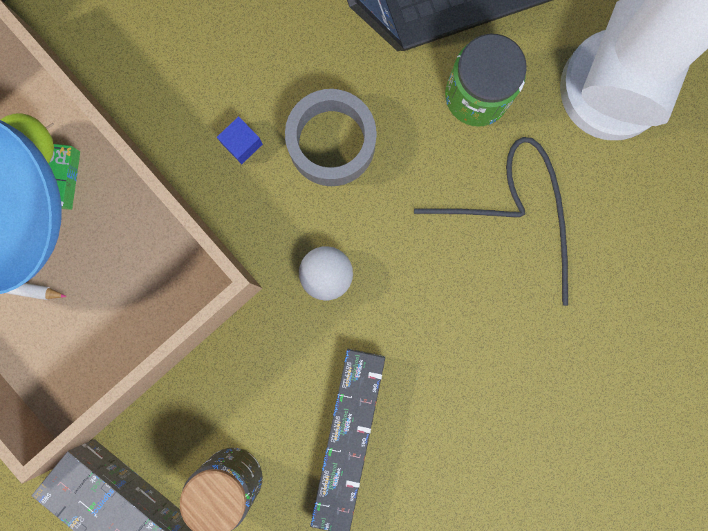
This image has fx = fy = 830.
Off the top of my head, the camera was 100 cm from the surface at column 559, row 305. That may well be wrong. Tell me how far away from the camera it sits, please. Somewhere near 95.4 cm.
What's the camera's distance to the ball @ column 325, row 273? Somewhere near 89.6 cm.
